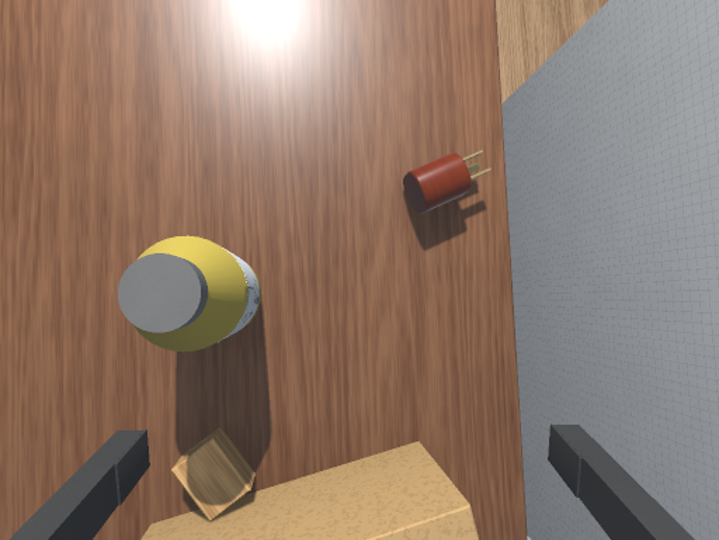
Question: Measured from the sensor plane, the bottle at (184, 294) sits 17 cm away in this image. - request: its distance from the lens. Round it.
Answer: The distance between the lens and the bottle at (184, 294) is 17 cm.

